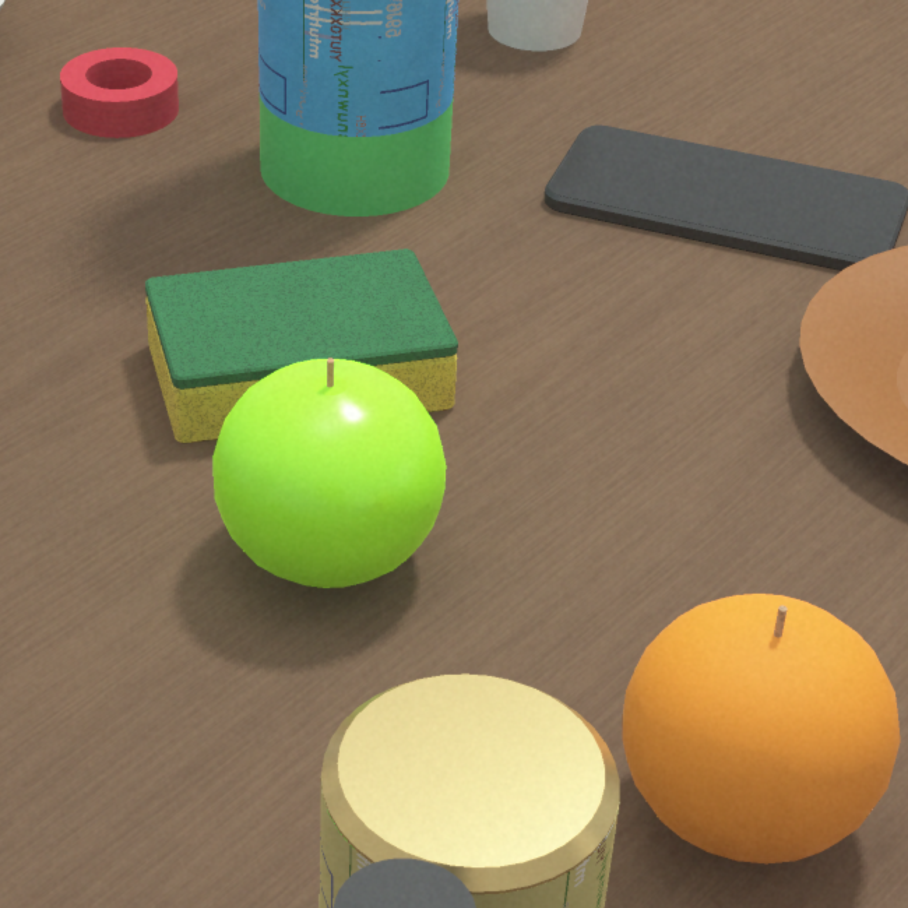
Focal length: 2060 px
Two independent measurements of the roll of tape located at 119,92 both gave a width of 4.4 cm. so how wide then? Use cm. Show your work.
Real size ≈ 4.4 cm (as stated)
There's nothing to calculate: the width is 4.4 cm.
